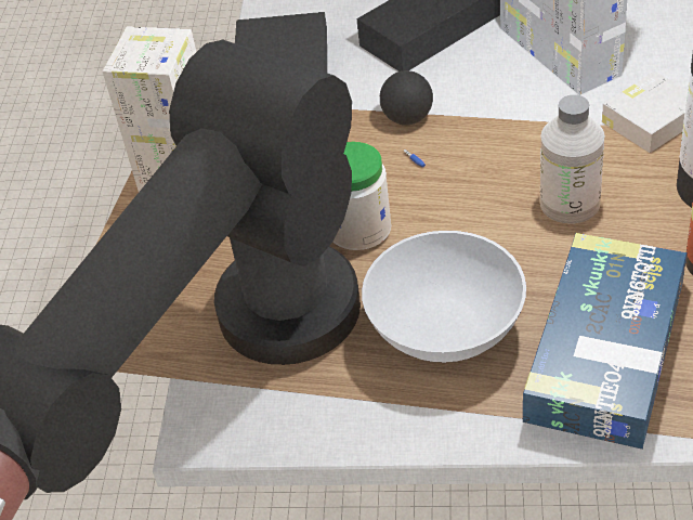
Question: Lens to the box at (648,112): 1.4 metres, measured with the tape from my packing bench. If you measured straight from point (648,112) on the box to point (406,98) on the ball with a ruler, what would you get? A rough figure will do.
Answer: approx. 0.3 metres

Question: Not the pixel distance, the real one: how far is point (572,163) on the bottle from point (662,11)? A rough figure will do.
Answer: approx. 0.4 metres

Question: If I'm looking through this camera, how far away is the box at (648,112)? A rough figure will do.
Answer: 1.4 metres

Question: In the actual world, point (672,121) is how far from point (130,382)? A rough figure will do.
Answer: approx. 1.2 metres

